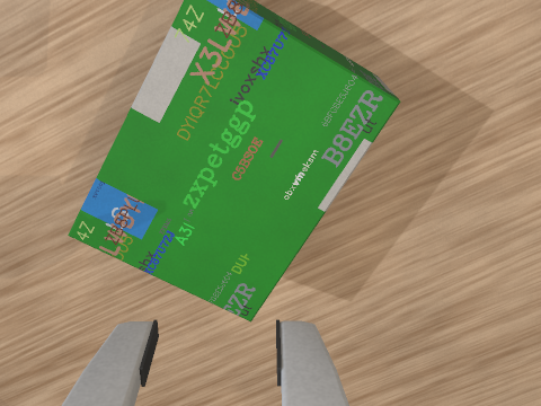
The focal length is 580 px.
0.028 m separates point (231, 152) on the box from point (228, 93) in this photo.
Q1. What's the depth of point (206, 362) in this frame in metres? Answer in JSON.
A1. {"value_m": 0.389}

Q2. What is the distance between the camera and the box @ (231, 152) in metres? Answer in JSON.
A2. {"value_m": 0.267}

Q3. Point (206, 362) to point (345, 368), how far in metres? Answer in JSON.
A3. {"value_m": 0.094}

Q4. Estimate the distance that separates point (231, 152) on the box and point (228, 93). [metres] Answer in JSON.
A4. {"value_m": 0.028}

